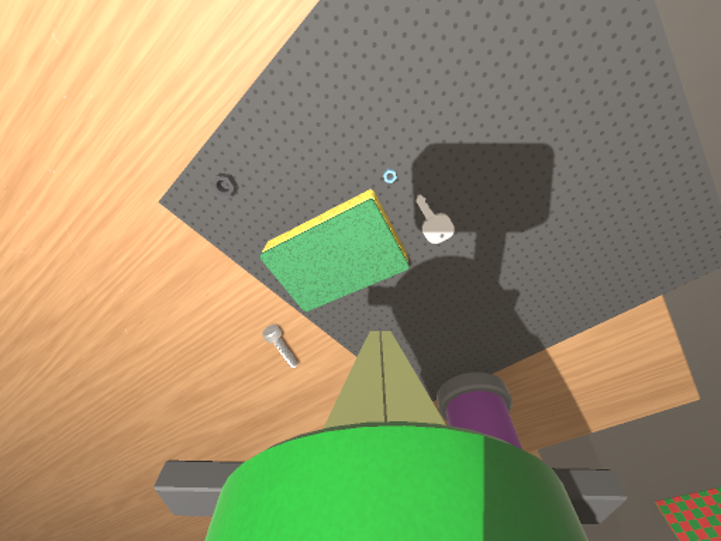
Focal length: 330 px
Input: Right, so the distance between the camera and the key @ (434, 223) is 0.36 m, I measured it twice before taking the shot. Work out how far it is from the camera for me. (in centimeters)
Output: 36 cm
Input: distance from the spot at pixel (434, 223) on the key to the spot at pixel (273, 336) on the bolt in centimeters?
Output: 25.8 cm
